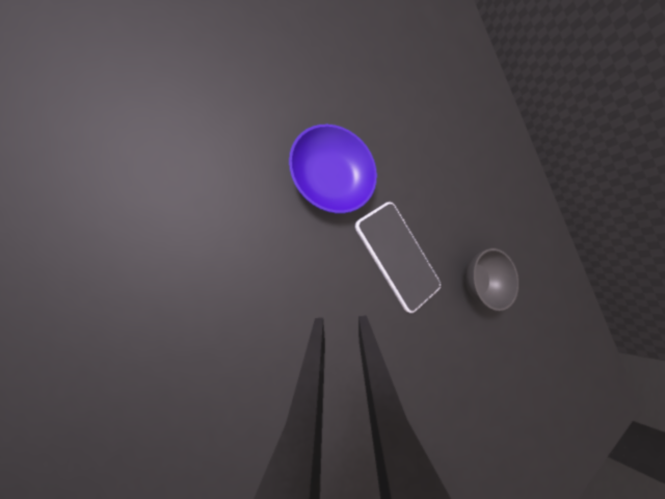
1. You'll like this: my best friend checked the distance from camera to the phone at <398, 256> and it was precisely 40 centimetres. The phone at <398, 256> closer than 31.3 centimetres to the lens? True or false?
False
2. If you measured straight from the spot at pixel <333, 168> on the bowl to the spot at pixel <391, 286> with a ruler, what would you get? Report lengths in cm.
I get 21.1 centimetres.
